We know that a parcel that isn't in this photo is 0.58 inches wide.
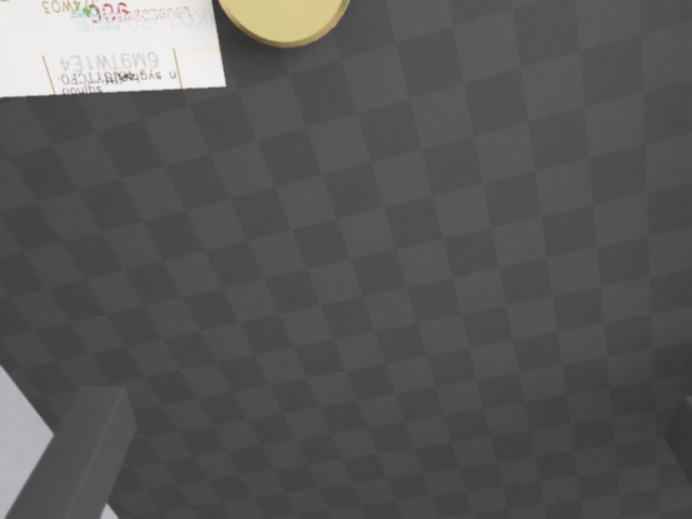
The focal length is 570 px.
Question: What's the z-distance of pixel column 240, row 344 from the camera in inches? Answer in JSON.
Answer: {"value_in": 20.5}

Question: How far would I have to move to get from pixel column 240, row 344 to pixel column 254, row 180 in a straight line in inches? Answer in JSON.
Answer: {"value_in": 6.5}

